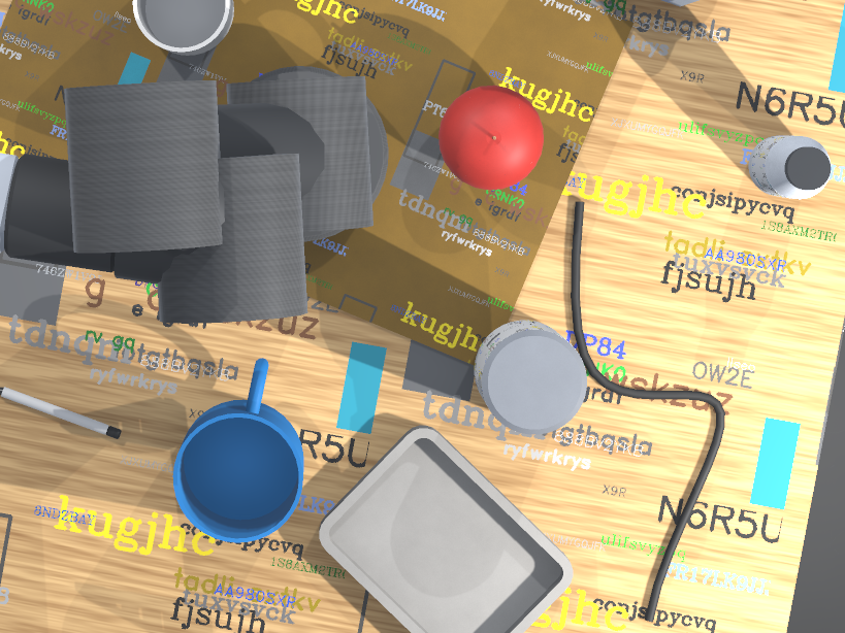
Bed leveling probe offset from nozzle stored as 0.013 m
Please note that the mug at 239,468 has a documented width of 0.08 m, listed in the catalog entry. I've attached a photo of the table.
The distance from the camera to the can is 1.66 m.
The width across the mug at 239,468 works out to 0.08 m.
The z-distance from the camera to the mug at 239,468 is 1.75 m.
